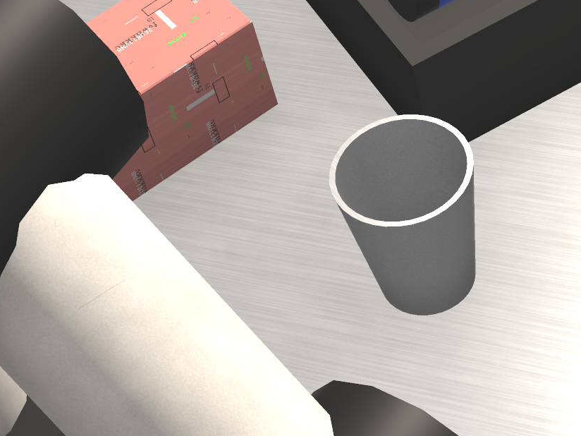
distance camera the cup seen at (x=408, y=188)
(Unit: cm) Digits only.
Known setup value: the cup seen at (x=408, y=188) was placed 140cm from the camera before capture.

140

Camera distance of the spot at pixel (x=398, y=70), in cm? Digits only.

145.2

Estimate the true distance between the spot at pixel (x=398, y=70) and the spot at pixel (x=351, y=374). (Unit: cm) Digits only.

22.8

